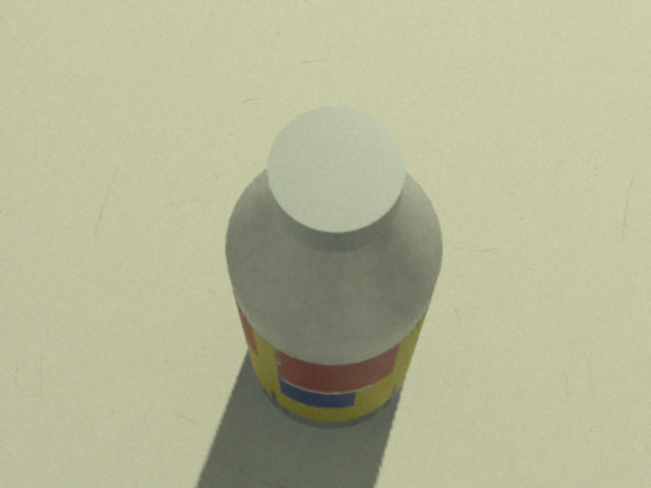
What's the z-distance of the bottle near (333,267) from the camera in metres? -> About 0.247 meters.
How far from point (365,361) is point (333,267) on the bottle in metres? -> Looks like 0.046 meters.
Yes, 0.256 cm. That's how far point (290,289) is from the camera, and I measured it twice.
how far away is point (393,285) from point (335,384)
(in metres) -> Estimated: 0.057 meters.
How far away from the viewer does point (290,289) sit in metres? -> 0.256 cm can't be right. It looks like about 0.256 meters.
